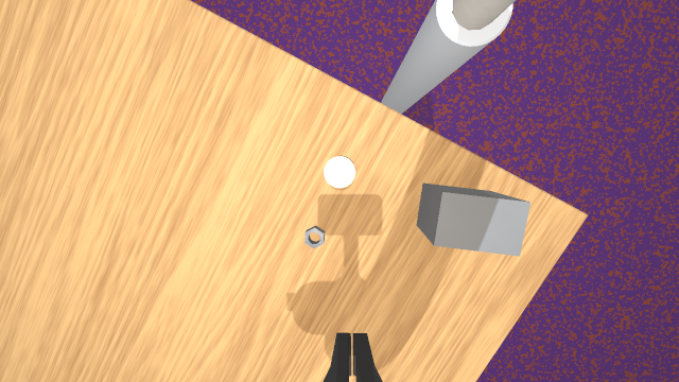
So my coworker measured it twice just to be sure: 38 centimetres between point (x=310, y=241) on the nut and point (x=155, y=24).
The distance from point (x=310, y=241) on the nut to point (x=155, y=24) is 38 centimetres.
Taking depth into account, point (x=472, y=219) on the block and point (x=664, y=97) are 137.4 centimetres apart.
